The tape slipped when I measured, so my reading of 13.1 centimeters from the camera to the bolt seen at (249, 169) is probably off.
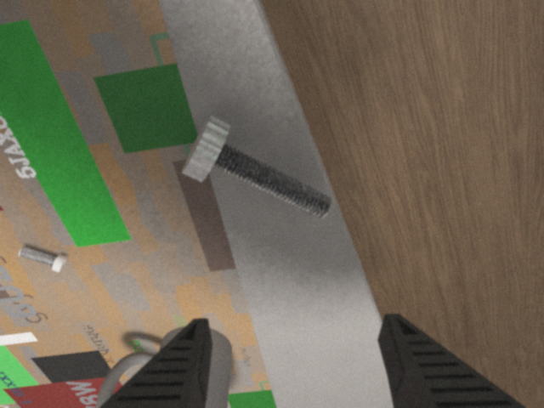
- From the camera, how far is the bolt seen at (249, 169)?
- 22.4 centimeters
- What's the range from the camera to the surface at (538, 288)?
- 146.5 centimeters
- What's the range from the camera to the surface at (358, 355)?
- 36.8 centimeters
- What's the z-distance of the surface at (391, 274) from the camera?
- 141.2 centimeters
